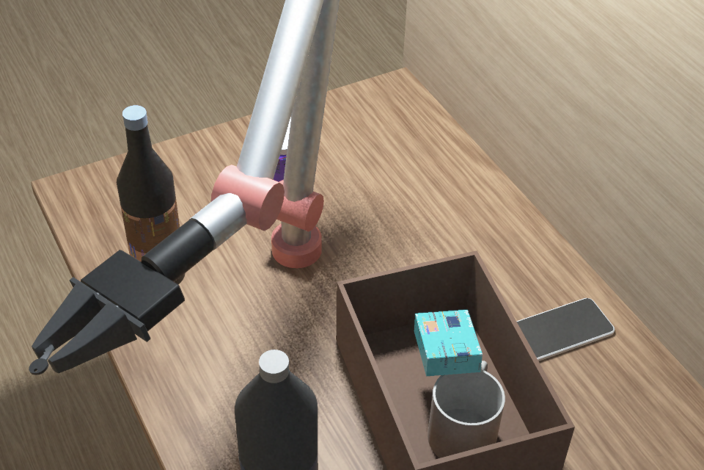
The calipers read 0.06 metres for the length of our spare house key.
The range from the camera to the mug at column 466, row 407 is 1.399 metres.
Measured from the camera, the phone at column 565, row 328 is 1.502 metres away.
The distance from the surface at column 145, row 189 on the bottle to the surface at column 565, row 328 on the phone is 0.613 metres.
